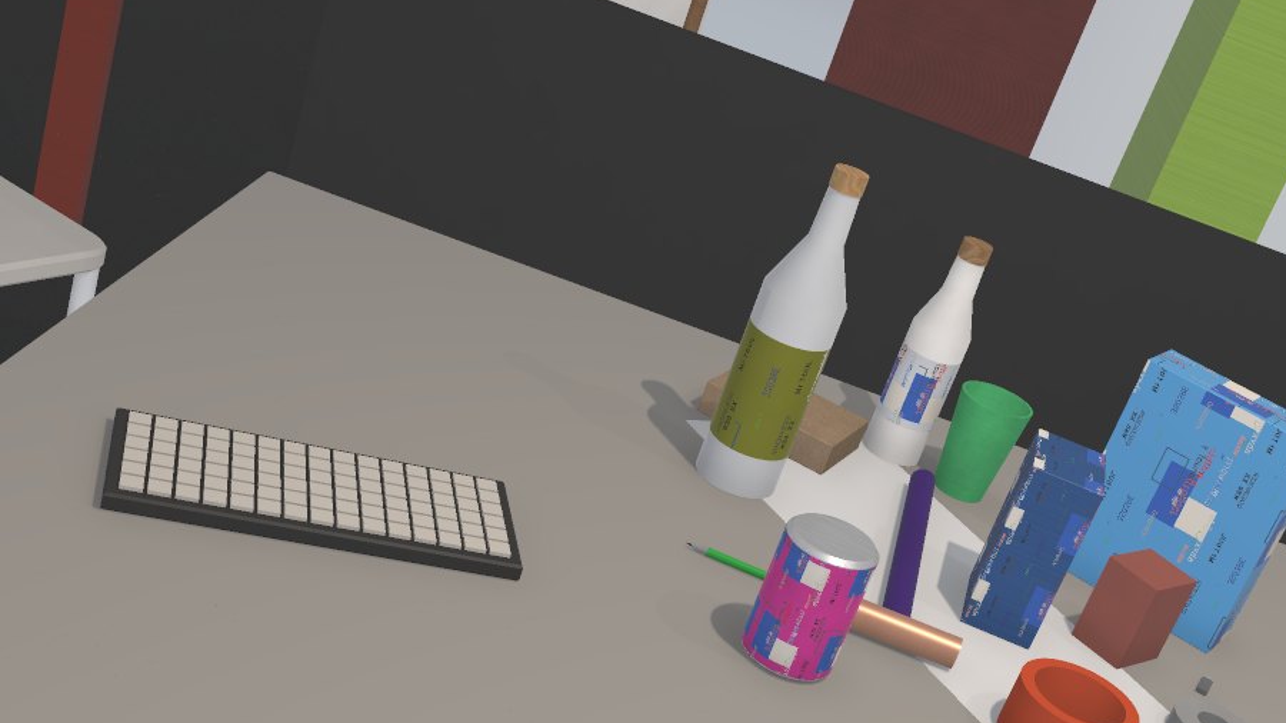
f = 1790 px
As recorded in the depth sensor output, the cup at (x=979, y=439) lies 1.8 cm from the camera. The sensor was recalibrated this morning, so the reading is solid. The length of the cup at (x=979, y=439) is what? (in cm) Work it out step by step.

1.8 cm can't be right, so I'll go by the picture.
Depth: about 176.1 cm
Endpoints: (950, 494), (1002, 389)
Span in pixels = sqrt((1002 - 950)^2 + (494 - 389)^2) = 117 px
Physical span = depth * span in pixels / focal length = 176.1 * 117 / 1790 = 11.5 cm
